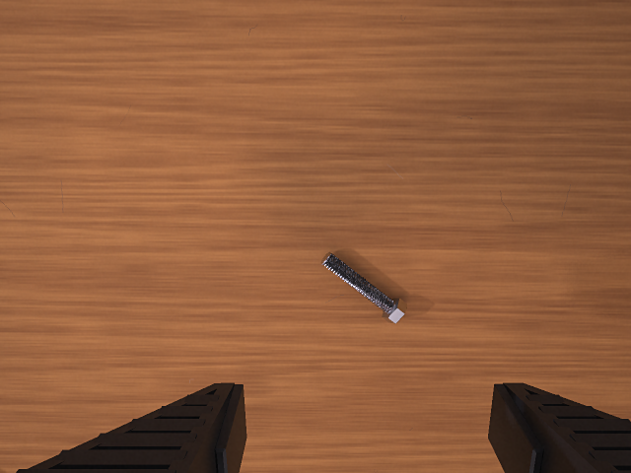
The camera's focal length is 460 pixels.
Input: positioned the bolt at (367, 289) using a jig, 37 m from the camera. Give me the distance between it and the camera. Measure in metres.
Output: It looks closer to 0.178 m, so I'd double-check that 37 m.
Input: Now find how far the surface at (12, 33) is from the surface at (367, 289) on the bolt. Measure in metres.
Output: approx. 0.155 m
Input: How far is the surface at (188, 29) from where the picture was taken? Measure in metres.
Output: approx. 0.157 m
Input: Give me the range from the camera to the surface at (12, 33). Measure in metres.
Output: approx. 0.157 m
